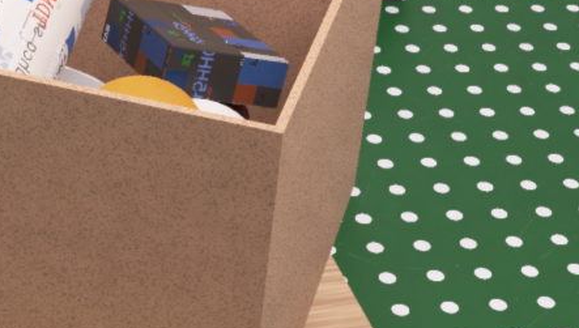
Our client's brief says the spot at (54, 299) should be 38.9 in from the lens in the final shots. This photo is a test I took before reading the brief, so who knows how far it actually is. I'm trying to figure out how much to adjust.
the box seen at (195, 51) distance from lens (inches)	33.5
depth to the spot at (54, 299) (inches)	29
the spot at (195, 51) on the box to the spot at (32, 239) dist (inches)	6.8
